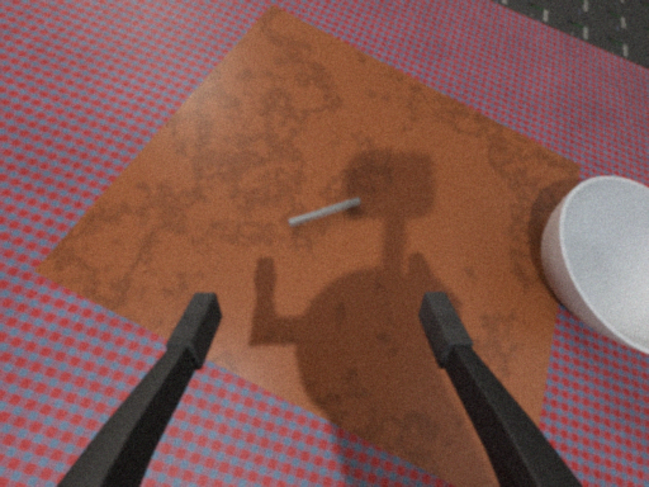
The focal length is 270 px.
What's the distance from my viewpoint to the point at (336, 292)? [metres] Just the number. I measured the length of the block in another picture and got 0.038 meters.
0.198
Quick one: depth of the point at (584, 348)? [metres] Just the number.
0.218
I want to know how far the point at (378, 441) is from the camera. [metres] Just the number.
0.175
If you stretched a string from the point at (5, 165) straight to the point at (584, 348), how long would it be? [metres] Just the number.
0.459
